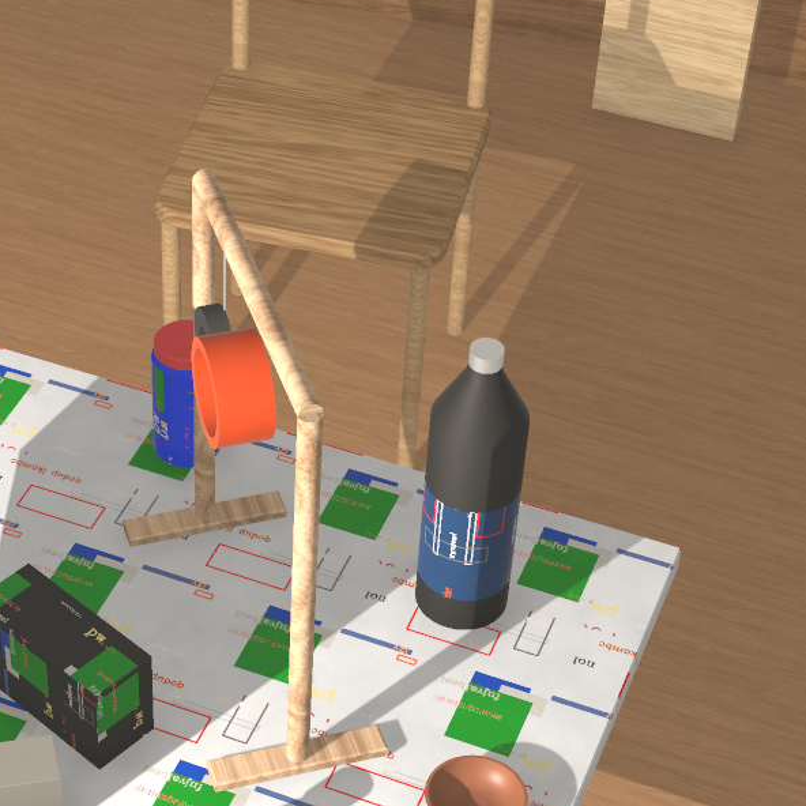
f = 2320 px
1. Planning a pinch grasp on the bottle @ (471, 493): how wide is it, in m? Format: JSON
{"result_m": 0.08}
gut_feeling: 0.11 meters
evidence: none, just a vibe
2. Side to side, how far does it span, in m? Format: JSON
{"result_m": 0.08}
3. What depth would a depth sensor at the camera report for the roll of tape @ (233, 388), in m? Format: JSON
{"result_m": 1.88}
